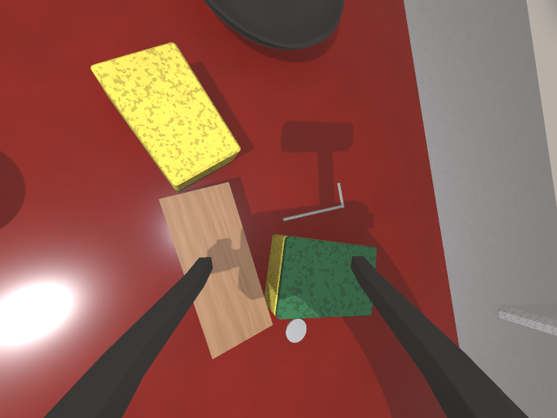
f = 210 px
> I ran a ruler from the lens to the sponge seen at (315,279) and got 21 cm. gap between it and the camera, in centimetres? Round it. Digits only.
21
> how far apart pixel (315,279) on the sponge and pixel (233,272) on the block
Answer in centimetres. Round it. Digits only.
8
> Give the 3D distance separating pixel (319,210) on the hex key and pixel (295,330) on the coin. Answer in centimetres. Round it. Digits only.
14
